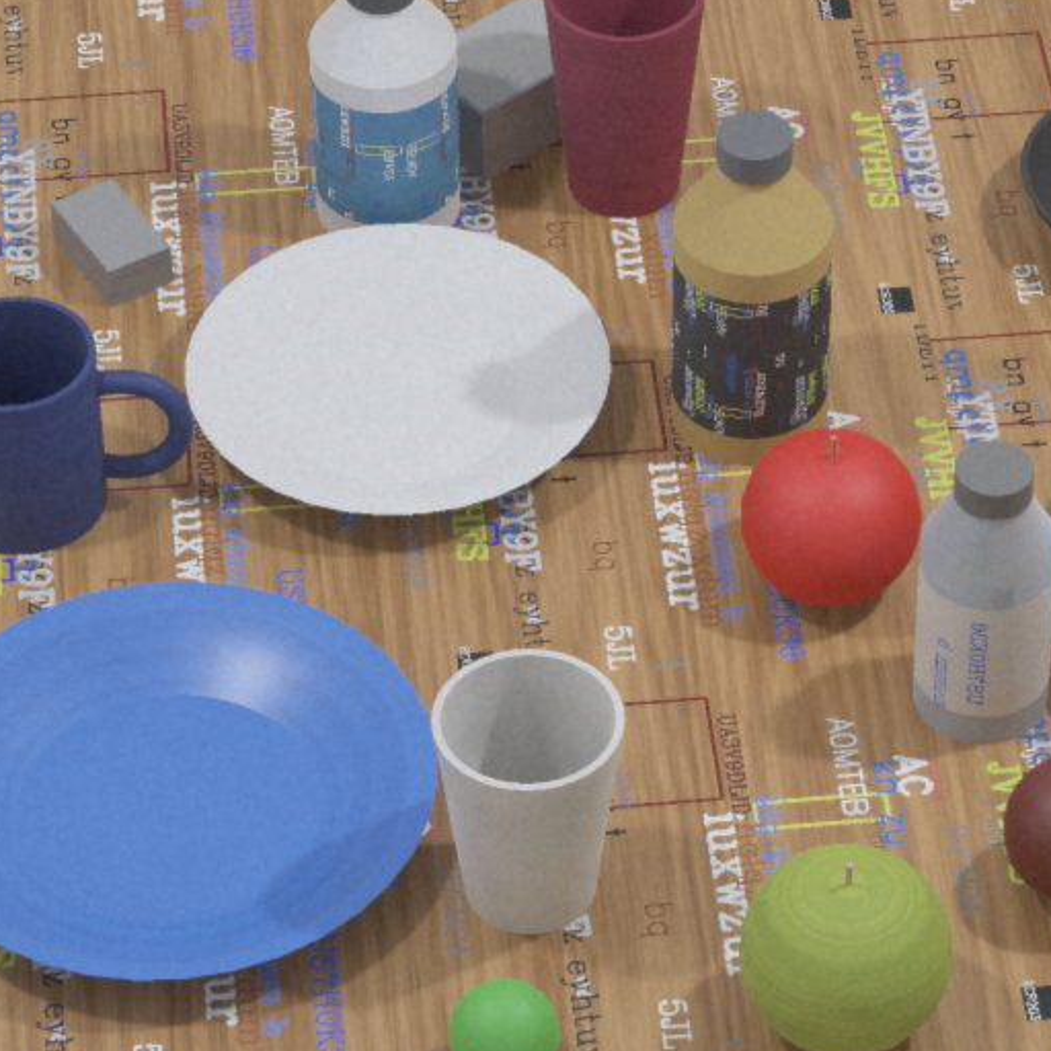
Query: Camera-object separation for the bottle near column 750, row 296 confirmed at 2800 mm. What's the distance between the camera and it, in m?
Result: 2.8 m
